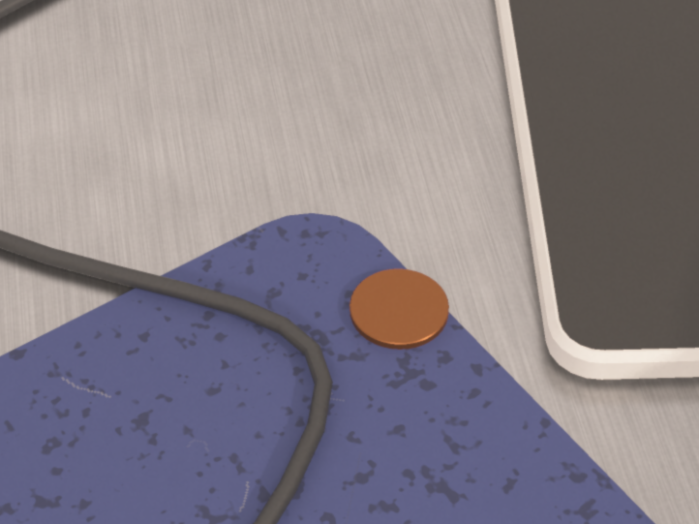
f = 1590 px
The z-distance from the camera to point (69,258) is 32.7cm.
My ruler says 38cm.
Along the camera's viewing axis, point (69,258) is 38cm out.
